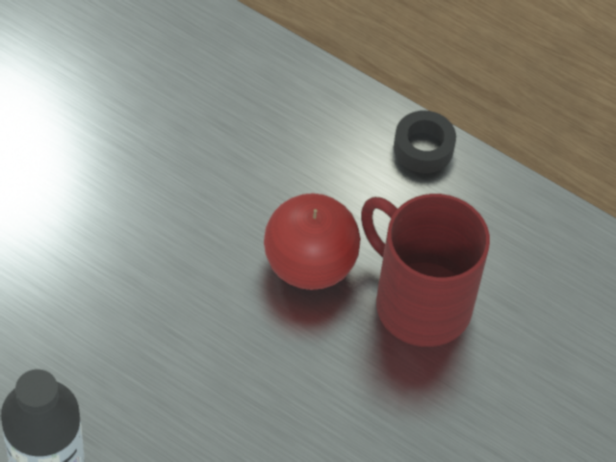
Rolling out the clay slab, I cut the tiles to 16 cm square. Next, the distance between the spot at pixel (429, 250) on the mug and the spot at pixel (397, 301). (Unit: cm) The distance is about 8 cm.
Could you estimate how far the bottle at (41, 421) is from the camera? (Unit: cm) The depth is 139 cm.
